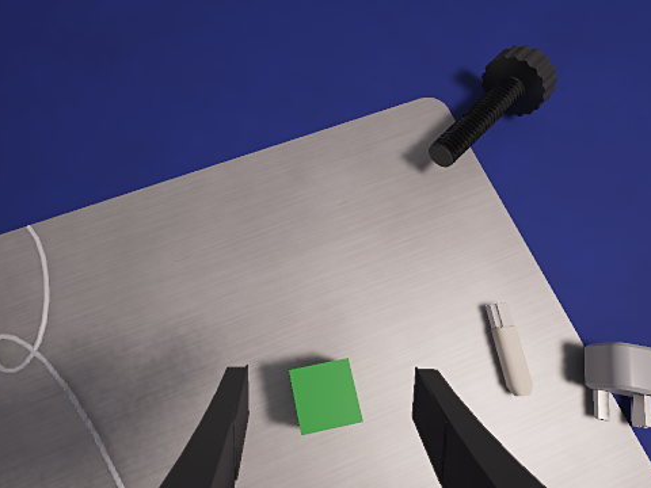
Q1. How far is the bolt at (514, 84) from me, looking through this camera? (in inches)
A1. 12

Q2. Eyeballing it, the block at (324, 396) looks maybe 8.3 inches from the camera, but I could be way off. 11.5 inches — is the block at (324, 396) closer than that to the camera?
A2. yes

